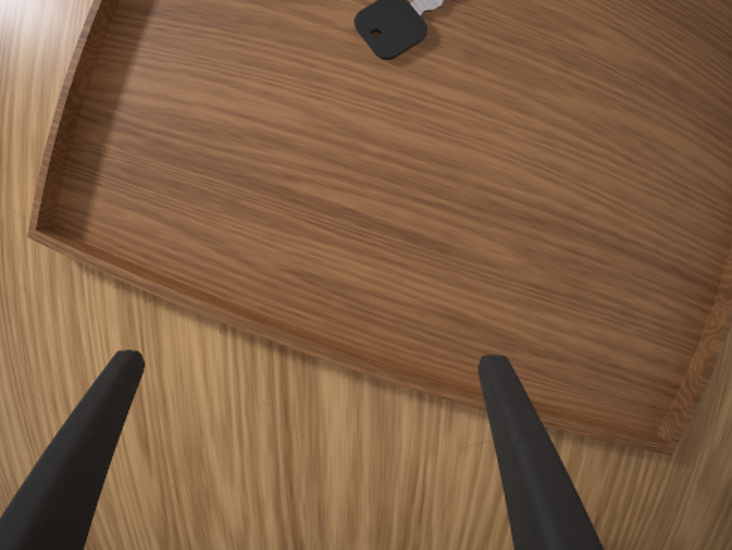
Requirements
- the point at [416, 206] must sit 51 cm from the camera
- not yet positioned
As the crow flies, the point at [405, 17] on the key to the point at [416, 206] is 7 cm.
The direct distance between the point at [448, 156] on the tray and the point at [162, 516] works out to 22 cm.
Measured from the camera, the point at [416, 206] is 16 cm away.
